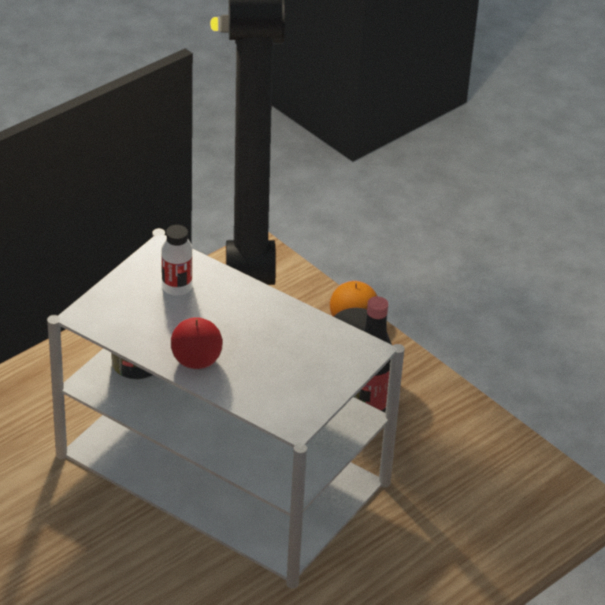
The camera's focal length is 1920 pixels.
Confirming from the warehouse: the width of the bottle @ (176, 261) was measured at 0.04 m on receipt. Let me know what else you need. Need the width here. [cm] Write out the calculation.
Actual size = 4.0 cm, as given
There's nothing to calculate: the width is 4.0 cm.
